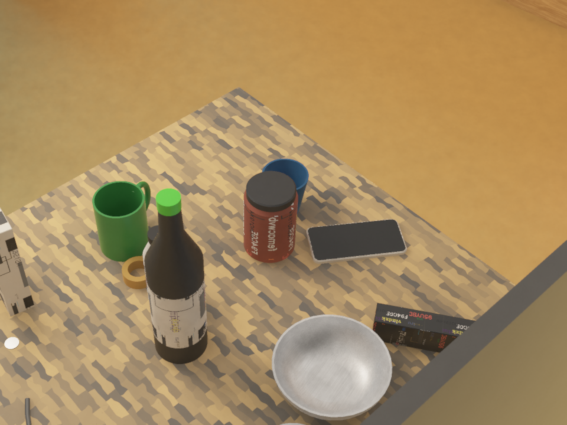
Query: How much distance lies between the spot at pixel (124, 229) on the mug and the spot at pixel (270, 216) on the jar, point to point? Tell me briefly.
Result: Just about 8.7 in.
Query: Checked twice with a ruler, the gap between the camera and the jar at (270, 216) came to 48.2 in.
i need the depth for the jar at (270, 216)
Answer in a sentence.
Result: The stated value is 48.2 in.
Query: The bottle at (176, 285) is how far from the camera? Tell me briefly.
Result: 41.4 in.
